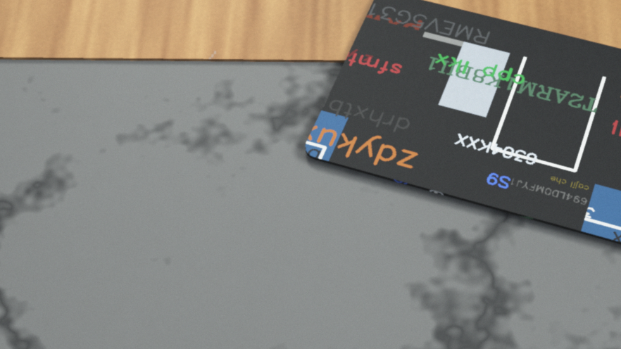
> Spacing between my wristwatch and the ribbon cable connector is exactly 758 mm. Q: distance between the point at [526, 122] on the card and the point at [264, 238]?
A string stretched from the point at [526, 122] on the card to the point at [264, 238] would measure 65 mm.
